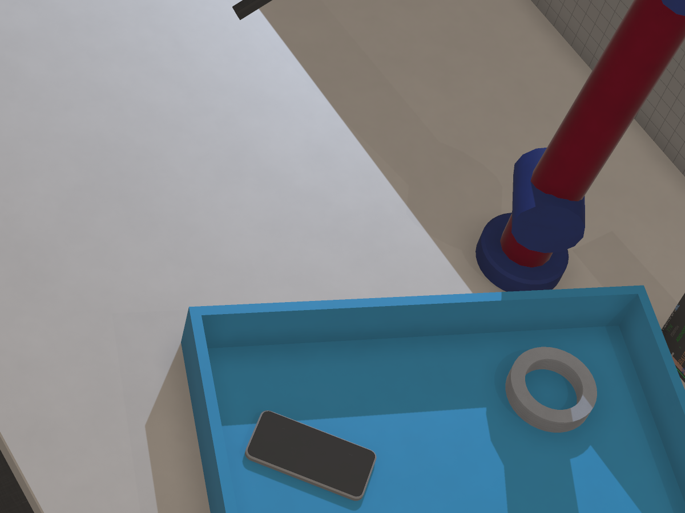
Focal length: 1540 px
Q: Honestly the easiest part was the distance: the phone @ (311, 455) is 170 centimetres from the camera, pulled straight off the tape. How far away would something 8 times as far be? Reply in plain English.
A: That would be 1360 centimetres.
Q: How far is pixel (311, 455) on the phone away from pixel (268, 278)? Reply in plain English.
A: In the real scene, pixel (311, 455) on the phone and pixel (268, 278) are separated by 25 centimetres, point to point.
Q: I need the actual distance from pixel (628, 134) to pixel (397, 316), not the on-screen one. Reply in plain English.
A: Measured point to point, pixel (628, 134) and pixel (397, 316) are 53 centimetres apart.
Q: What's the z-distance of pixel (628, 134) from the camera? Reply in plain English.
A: In camera coordinates, pixel (628, 134) has a depth of 214 centimetres.
